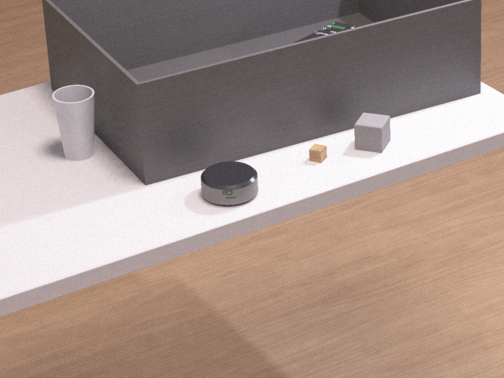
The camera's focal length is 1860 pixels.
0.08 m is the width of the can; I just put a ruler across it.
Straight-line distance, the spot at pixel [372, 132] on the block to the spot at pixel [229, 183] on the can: 0.25 m.
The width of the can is 0.08 m.
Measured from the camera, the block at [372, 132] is 2.73 m away.
